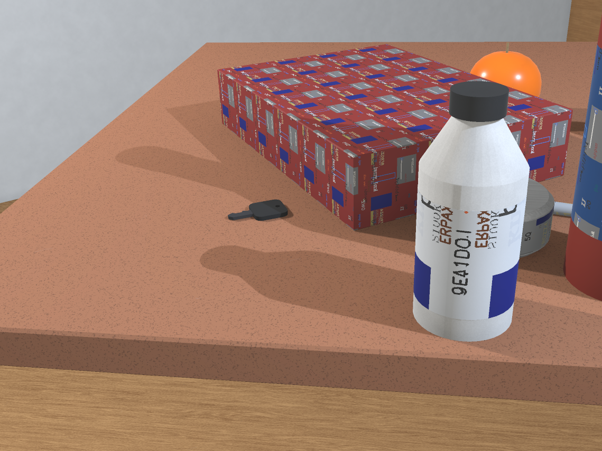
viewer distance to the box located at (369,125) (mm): 560
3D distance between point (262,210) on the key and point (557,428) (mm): 1339
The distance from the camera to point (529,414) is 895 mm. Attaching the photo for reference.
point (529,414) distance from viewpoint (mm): 895
